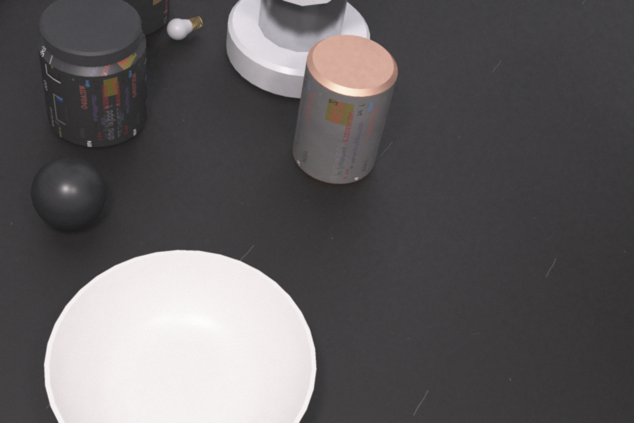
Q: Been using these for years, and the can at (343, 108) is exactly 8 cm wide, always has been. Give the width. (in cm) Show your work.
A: Physical size = 8.0 cm (your figure)
So the width is 8.0 cm.
